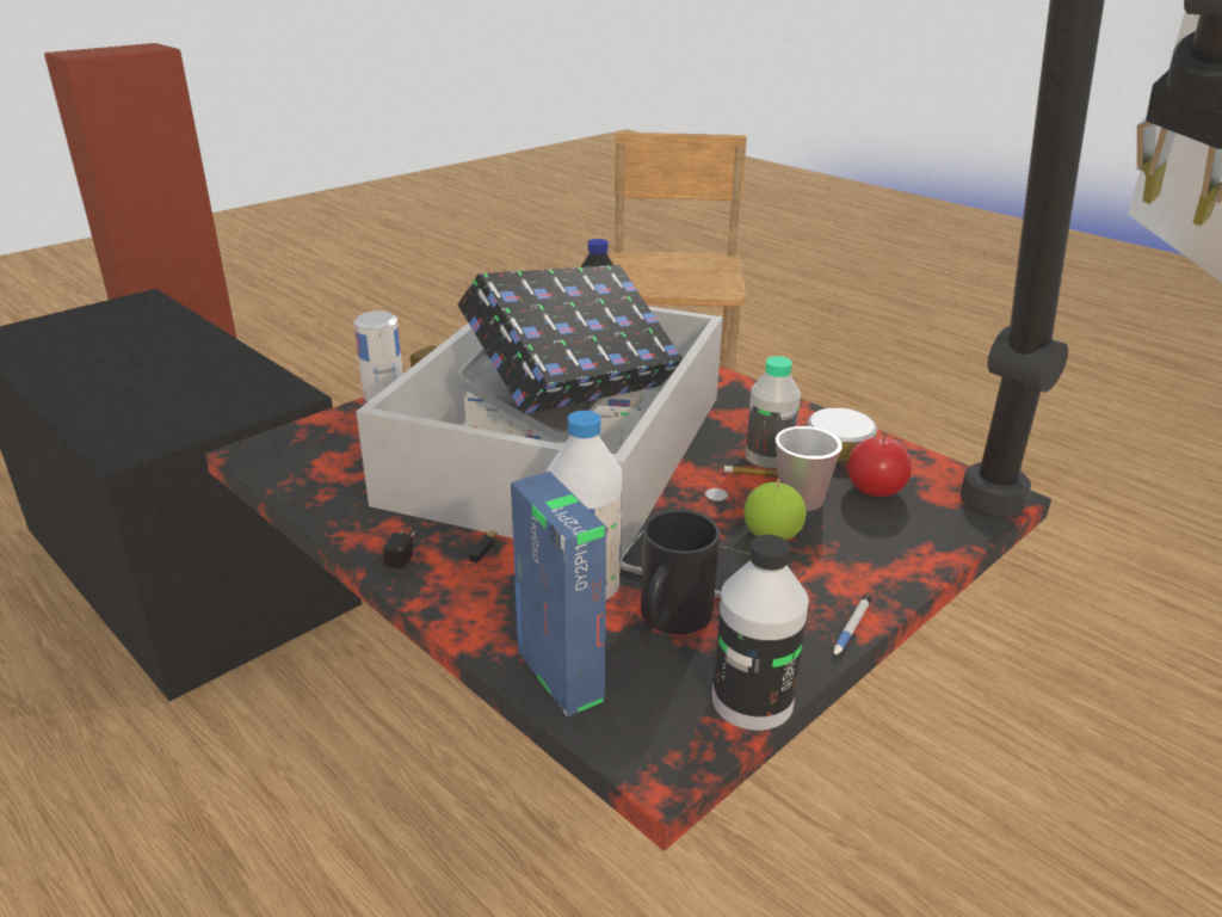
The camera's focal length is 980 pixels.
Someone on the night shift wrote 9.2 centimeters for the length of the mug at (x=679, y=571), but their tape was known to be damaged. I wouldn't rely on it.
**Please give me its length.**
Roughly 11.5 centimeters.

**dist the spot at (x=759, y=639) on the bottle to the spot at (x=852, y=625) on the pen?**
Roughly 19 centimeters.

